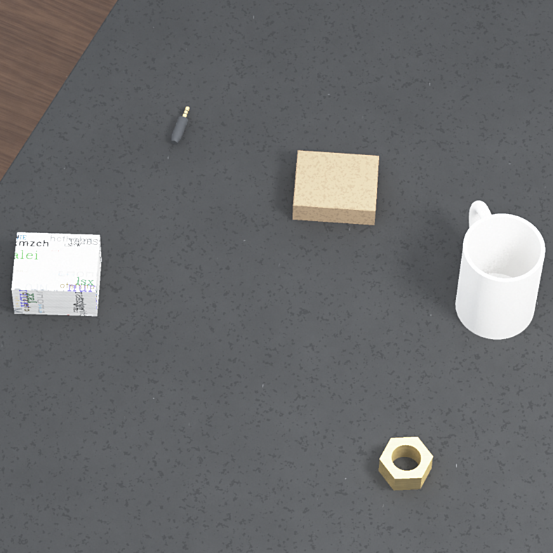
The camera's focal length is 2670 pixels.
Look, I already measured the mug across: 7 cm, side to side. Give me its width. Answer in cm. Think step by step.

Actual size ≈ 7.0 cm (given)
No estimate is needed, so the answer is 7.0 cm.
